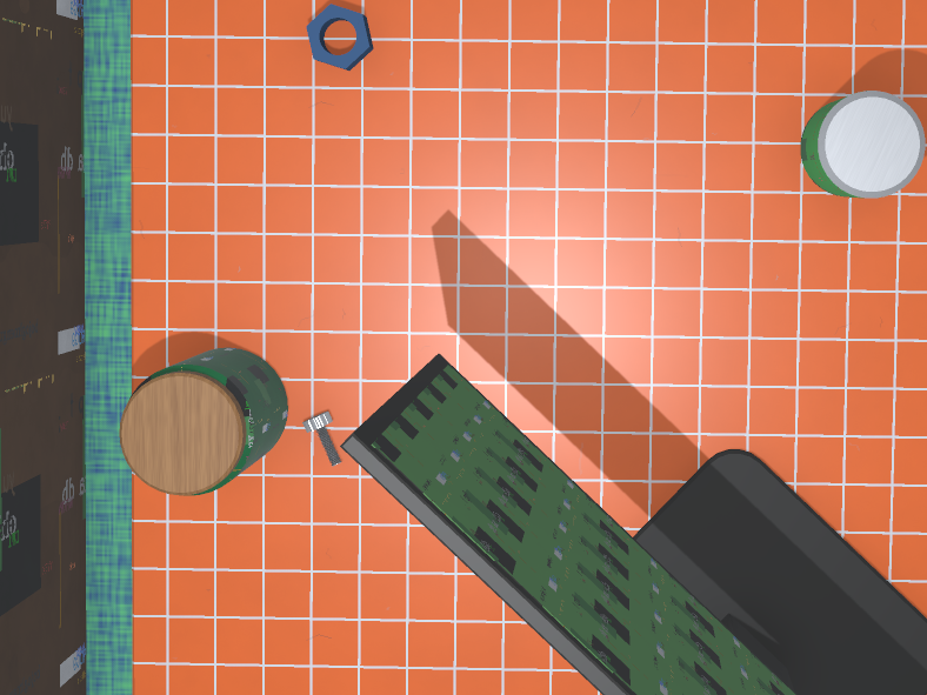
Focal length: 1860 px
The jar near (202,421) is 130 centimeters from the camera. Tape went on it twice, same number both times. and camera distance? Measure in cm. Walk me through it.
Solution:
Distance from the camera = 130.0 cm (as stated)
So the depth is 130.0 cm.
